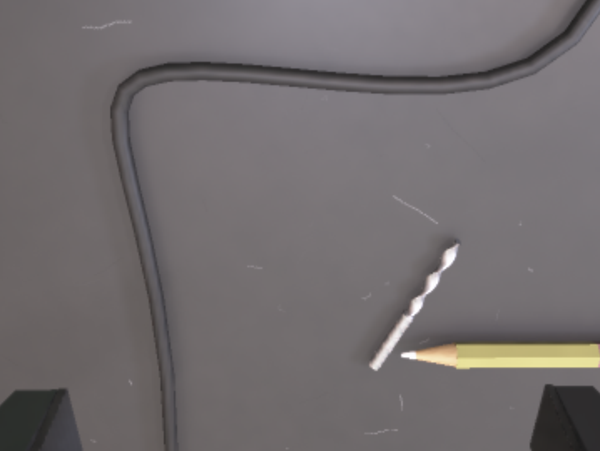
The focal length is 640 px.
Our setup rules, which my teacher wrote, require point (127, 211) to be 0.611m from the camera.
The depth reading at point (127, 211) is 0.222m.
